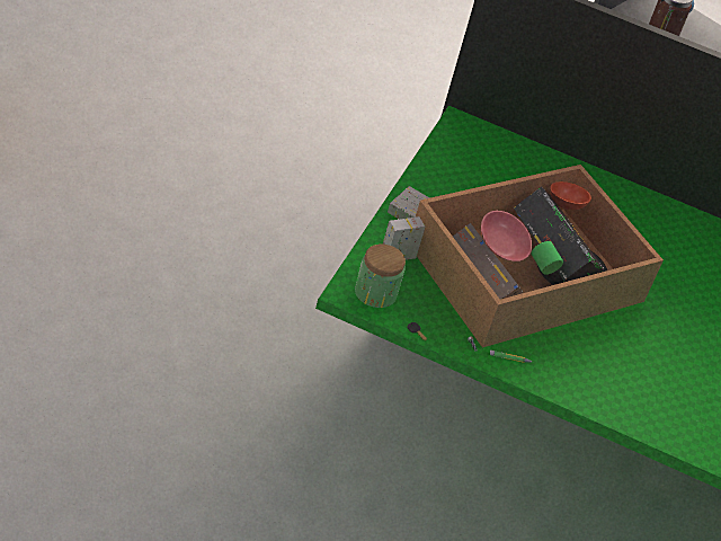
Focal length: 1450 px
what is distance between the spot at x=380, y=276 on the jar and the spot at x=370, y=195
1.48 m.
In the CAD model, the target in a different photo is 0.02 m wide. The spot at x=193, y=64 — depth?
4.5 m.
